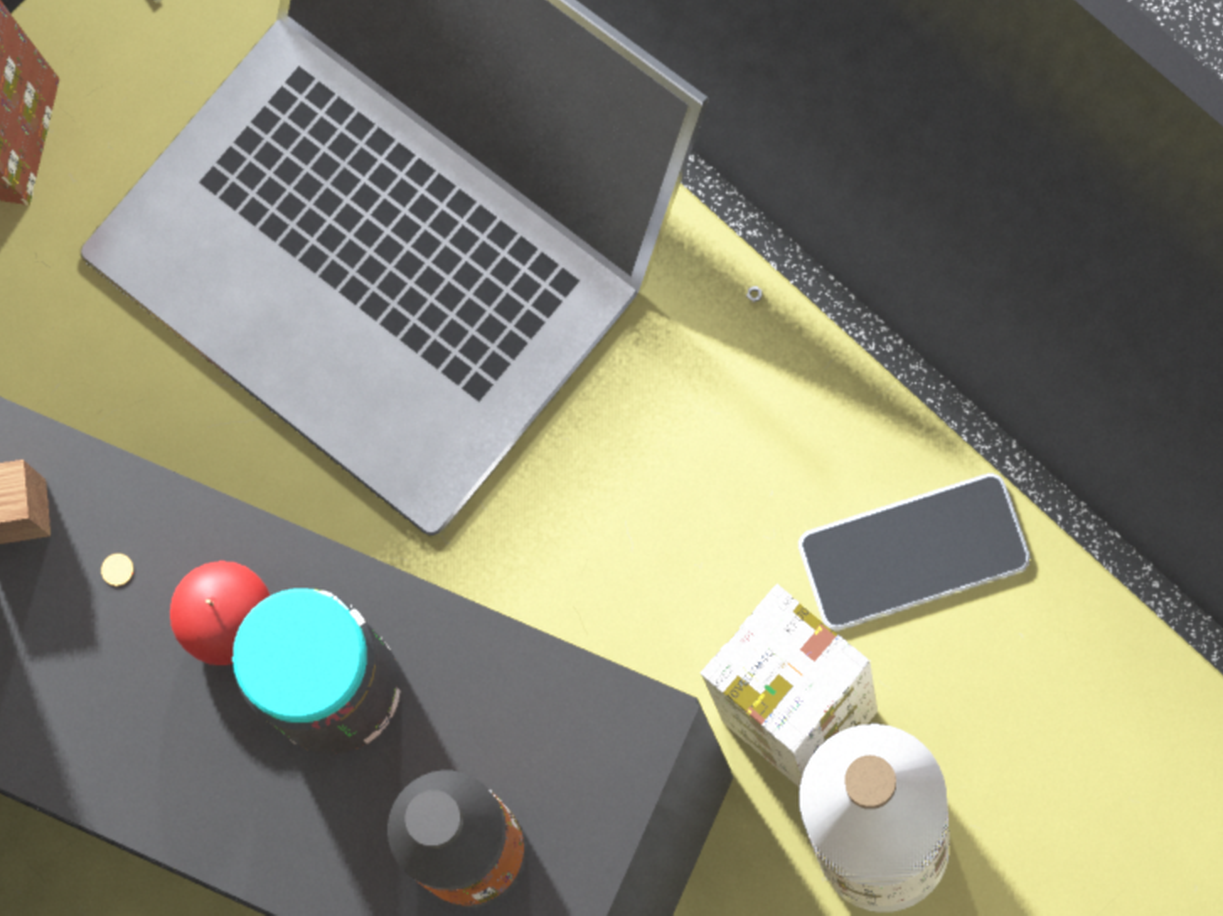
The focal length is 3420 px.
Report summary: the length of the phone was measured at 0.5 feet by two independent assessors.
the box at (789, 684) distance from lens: 7.3 feet
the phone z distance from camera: 8 feet
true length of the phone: 0.5 feet
